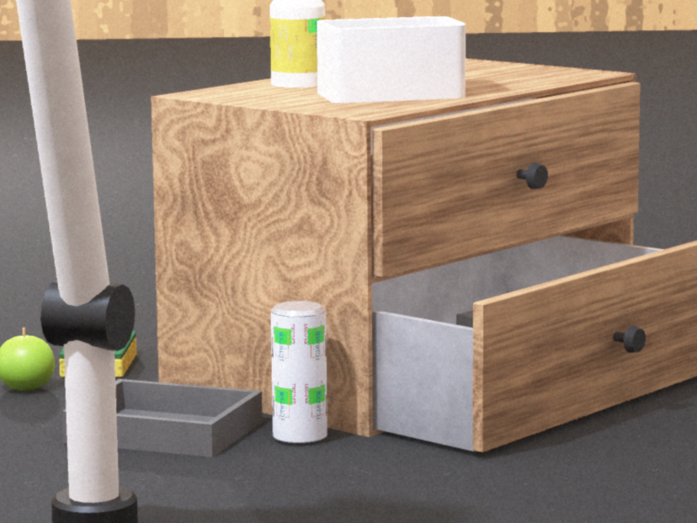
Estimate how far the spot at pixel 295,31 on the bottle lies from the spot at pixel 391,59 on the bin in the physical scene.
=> That's roughly 0.15 m.
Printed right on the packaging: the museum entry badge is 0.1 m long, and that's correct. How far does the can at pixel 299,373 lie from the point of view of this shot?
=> Roughly 2.24 m from the viewpoint.
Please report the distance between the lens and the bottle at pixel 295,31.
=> 2.47 m or so.
